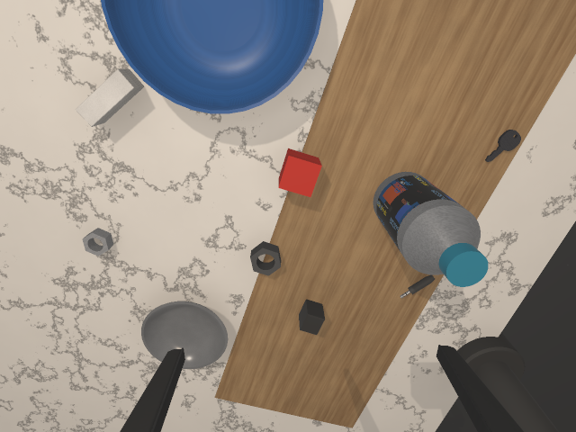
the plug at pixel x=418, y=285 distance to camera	0.416 meters
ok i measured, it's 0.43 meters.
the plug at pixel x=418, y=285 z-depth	0.43 meters
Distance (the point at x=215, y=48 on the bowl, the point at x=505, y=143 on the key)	0.315 meters
